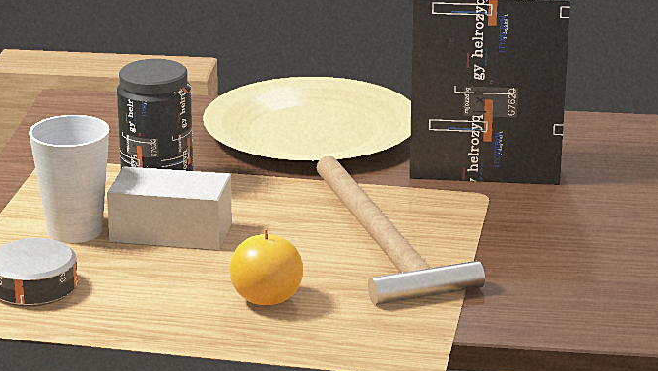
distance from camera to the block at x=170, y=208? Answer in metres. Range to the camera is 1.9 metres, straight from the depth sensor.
1.9
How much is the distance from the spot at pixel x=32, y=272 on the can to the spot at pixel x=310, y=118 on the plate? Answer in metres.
0.52
